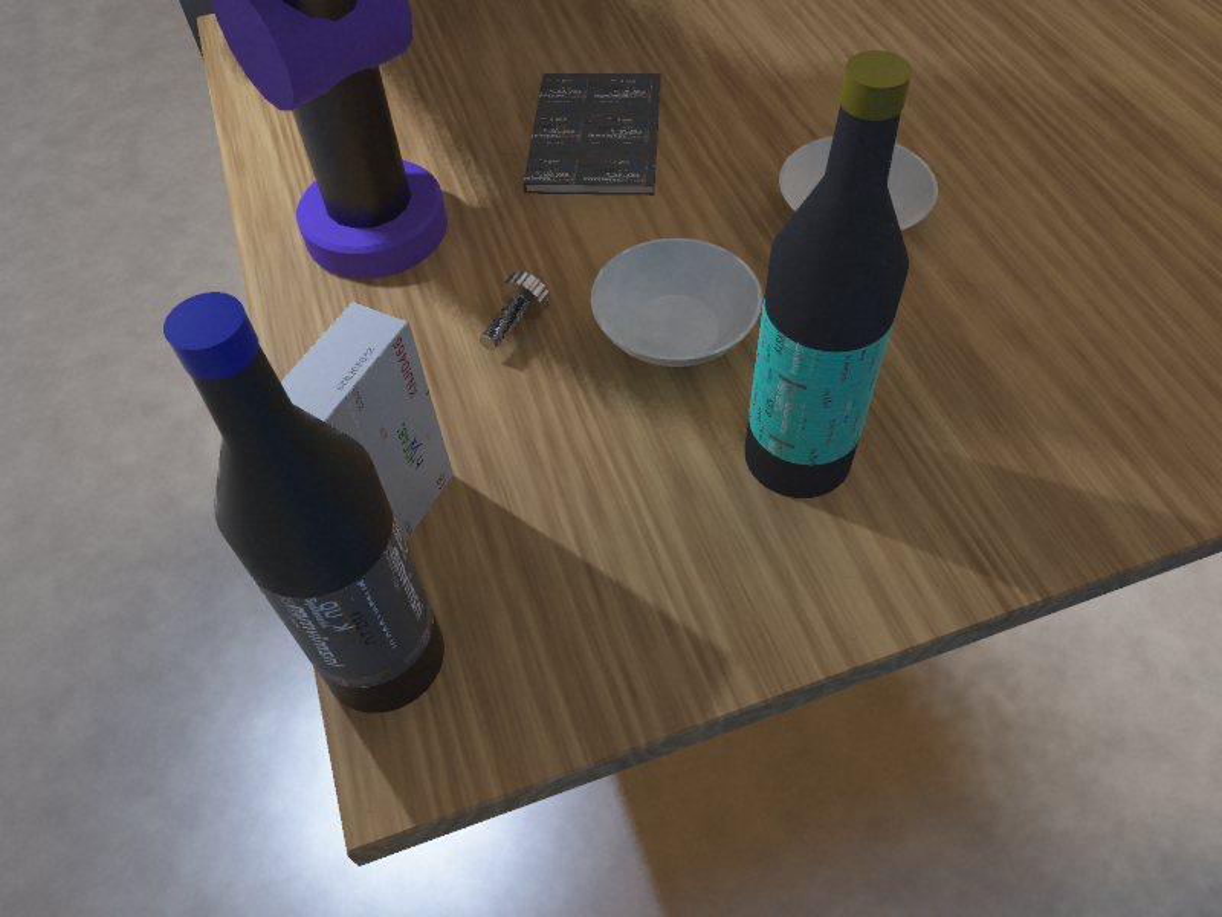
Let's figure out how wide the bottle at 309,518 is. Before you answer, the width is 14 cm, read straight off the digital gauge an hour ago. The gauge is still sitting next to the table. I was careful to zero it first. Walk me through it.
Physical size ≈ 14.0 cm (given)
So the width is 14.0 cm.
